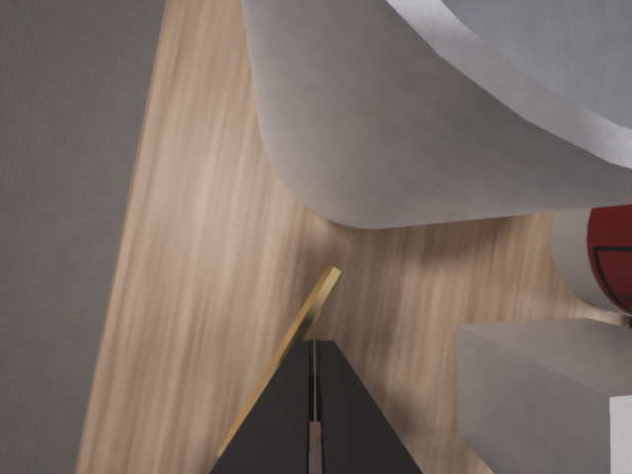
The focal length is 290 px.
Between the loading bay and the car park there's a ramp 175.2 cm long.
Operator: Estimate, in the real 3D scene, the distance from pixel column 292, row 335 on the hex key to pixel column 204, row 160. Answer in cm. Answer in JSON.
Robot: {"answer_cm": 7.3}
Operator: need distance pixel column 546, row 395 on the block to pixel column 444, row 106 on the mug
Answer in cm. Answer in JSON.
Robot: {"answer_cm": 9.6}
